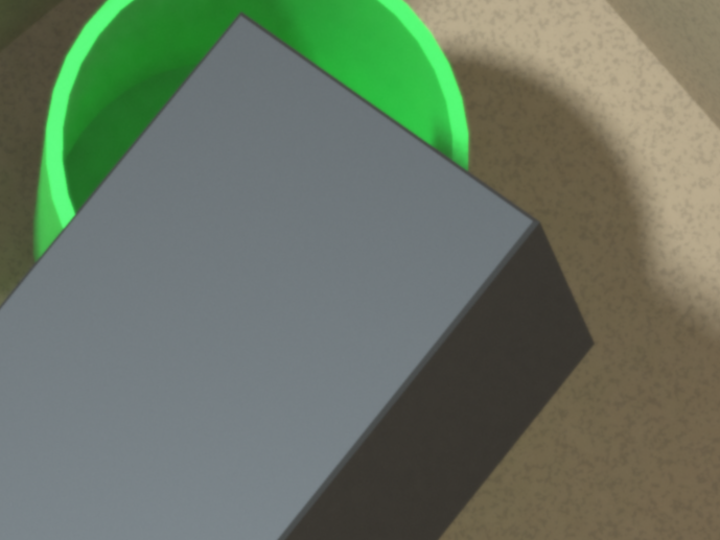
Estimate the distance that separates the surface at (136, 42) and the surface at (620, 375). 0.13 m
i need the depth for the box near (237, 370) 0.84 m
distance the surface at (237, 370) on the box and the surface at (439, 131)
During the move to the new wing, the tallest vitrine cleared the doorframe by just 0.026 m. 0.12 m
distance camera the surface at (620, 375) 1.02 m
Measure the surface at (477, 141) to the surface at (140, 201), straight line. 0.19 m
